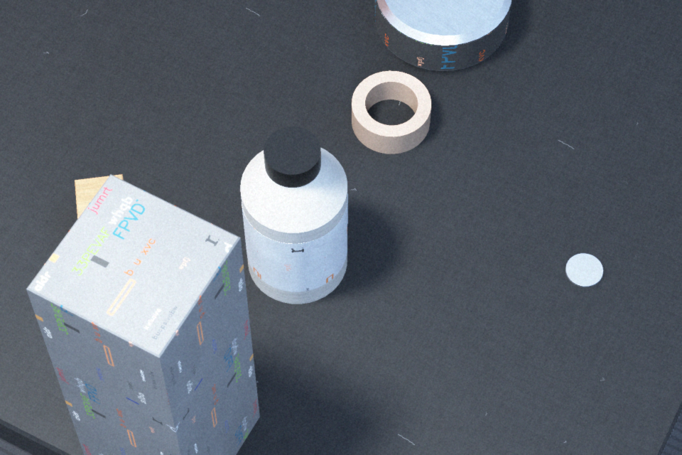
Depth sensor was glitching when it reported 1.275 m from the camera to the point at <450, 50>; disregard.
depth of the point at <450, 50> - 1.016 m.
